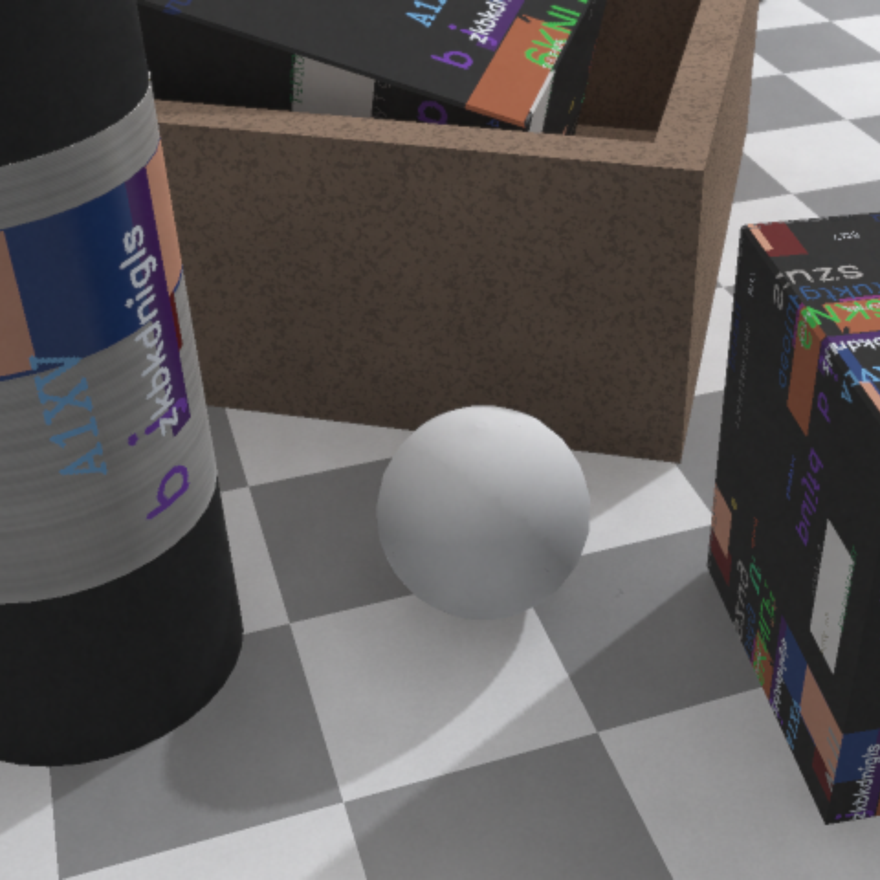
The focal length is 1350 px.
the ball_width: 0.04 meters.
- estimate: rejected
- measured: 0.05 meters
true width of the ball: 0.05 meters.
